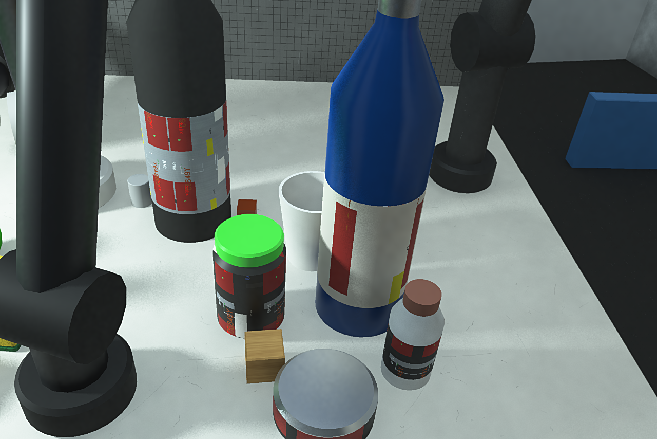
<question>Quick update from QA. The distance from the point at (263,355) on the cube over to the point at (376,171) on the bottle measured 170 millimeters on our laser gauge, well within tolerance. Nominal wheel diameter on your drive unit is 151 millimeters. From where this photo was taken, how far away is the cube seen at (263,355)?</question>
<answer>461 millimeters.</answer>
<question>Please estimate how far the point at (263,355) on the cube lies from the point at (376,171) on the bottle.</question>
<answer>170 millimeters.</answer>
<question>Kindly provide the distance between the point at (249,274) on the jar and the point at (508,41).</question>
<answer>371 millimeters.</answer>
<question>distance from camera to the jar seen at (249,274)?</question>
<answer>462 millimeters.</answer>
